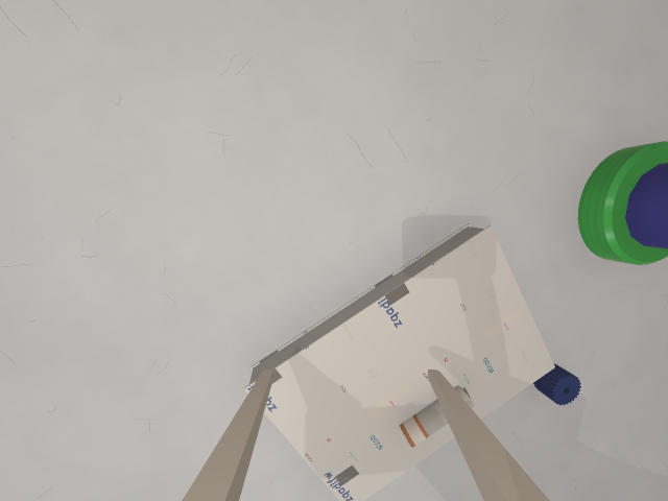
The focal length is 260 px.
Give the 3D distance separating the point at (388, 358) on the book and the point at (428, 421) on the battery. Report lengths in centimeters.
5 cm
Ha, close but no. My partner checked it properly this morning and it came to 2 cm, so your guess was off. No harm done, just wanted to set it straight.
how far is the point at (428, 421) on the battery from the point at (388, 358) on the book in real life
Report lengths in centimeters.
I get 2 cm.
